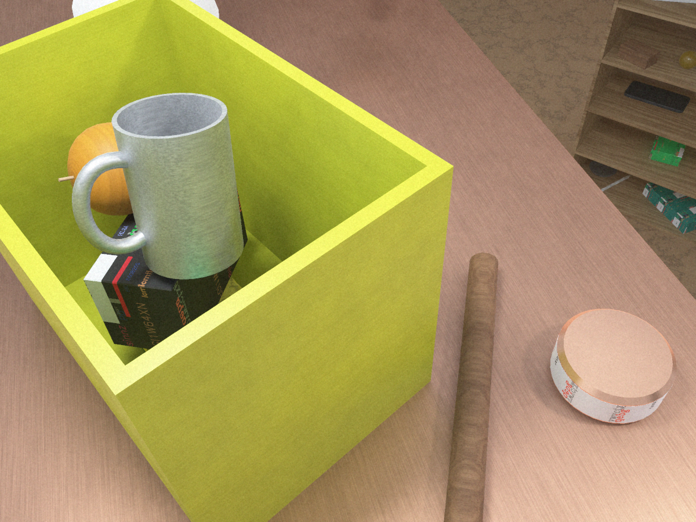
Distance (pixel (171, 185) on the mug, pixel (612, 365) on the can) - 333 millimeters.
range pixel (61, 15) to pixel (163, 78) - 511 millimeters.
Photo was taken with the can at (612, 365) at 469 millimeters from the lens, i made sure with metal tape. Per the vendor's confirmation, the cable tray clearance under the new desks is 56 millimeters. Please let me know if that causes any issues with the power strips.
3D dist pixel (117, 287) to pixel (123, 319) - 36 millimeters.
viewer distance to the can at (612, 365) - 469 millimeters.
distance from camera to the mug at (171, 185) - 385 millimeters.
